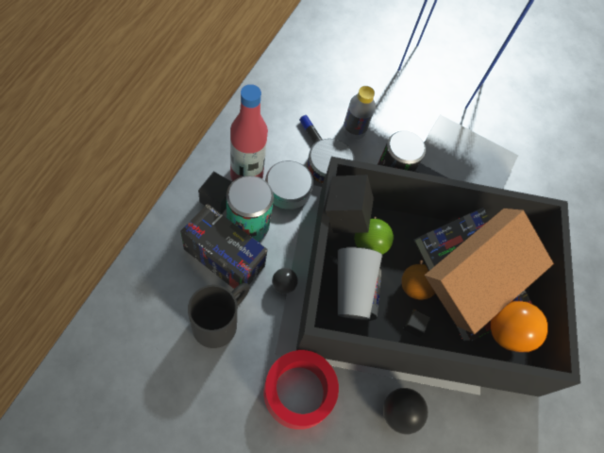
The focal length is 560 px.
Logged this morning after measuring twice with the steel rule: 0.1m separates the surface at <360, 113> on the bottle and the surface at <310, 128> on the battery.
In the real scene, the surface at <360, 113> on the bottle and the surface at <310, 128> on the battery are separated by 0.1m, point to point.
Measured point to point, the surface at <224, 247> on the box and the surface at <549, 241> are 0.52m apart.
